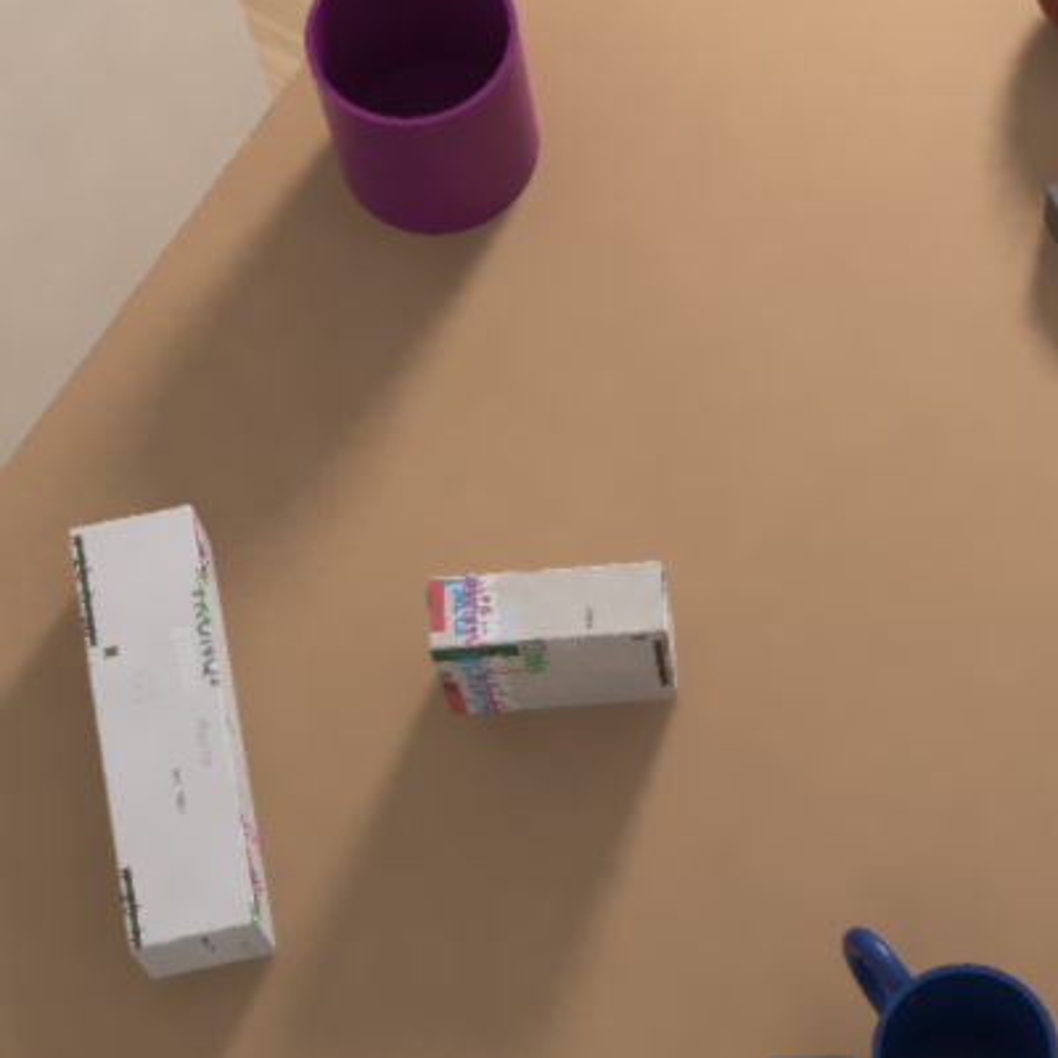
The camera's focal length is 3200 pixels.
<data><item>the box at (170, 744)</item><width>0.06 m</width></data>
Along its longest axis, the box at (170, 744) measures 0.2 m.
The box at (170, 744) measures 0.06 m across.
